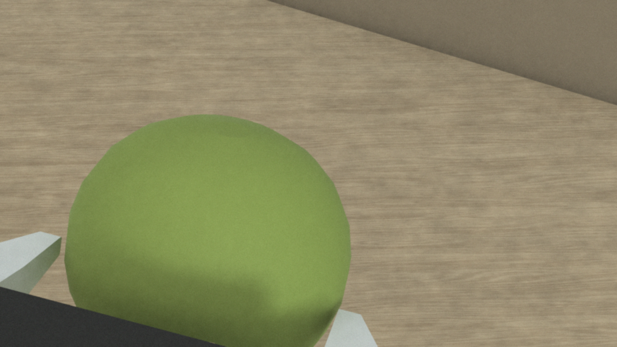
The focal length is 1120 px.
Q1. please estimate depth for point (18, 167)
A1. about 2264 mm

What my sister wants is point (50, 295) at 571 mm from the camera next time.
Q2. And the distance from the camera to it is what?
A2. about 1948 mm

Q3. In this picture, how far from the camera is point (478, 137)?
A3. about 2377 mm

